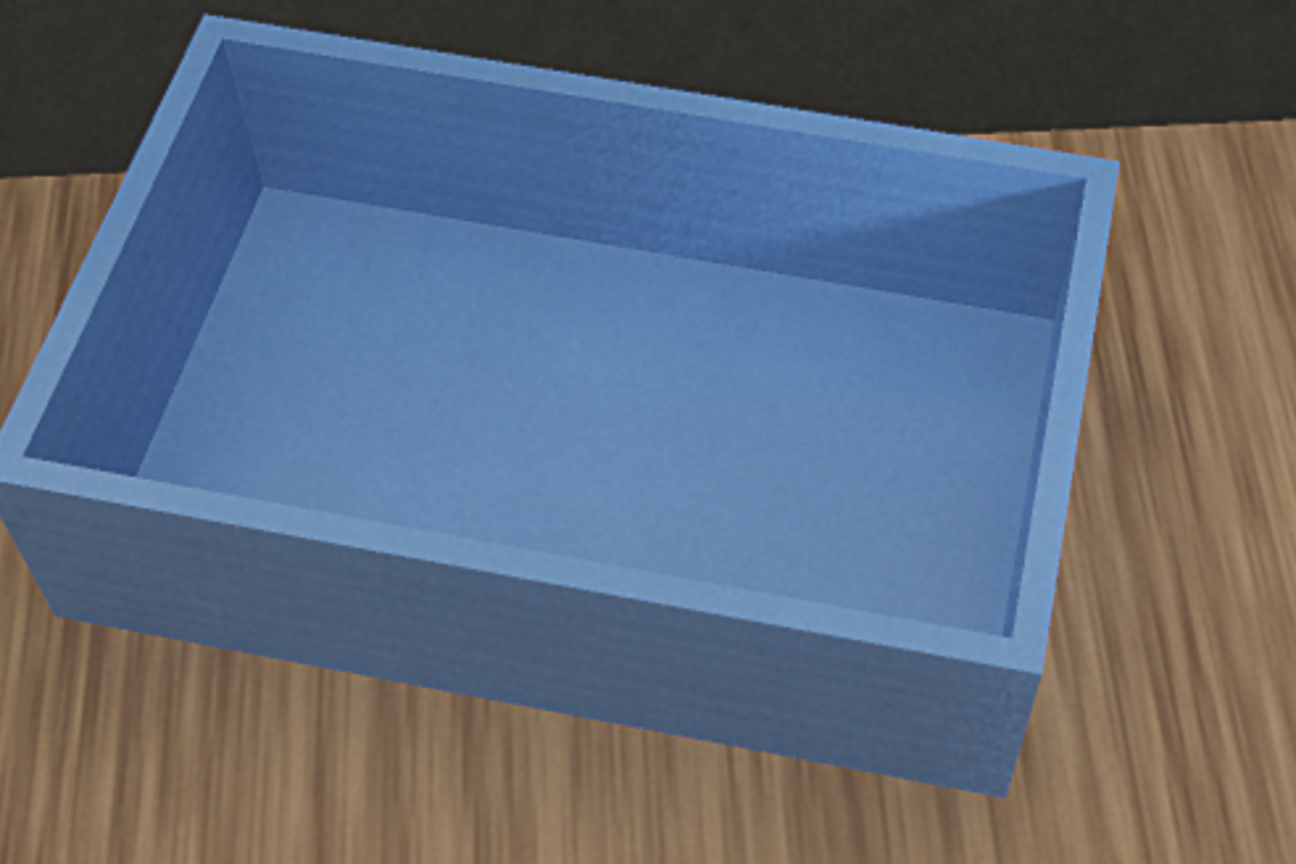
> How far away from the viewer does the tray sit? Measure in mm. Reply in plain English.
266 millimetres from the camera.
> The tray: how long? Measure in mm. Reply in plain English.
around 121 millimetres
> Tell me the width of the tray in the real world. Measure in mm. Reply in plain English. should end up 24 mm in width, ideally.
Roughly 81 millimetres.
